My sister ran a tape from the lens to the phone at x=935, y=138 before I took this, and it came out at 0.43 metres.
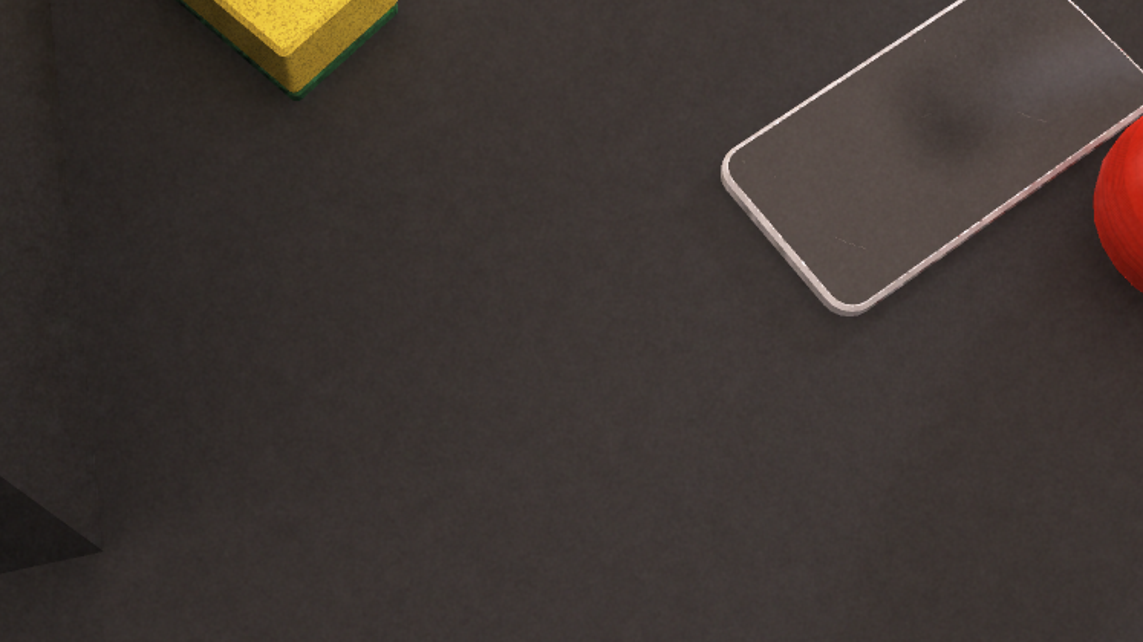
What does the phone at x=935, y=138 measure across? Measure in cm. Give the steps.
Distance = 43.0 cm (from the question)
Edge pixels: (880, 52), (996, 216)
Size in pixels = sqrt((996 - 880)^2 + (216 - 52)^2) = 201 px
Focal length ≈ 1420 px
True size = distance * size in pixels / focal length = 43.0 * 201 / 1420 = 6.1 cm
